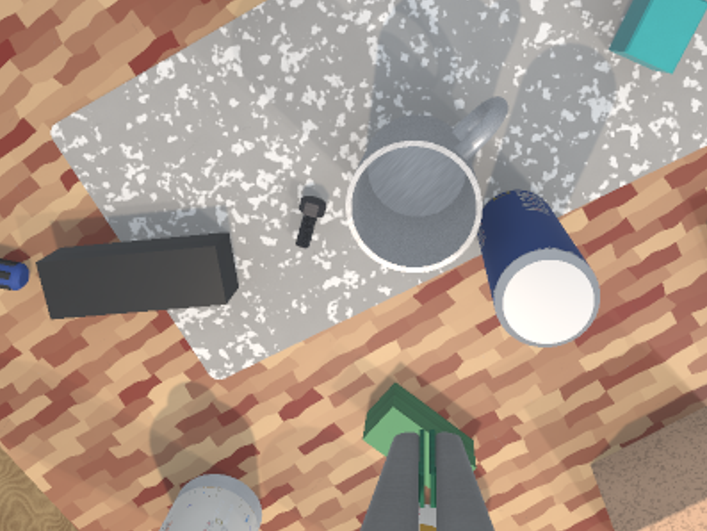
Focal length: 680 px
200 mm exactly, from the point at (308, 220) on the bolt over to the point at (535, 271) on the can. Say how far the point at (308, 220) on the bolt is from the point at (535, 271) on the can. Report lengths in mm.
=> The answer is 200 mm.
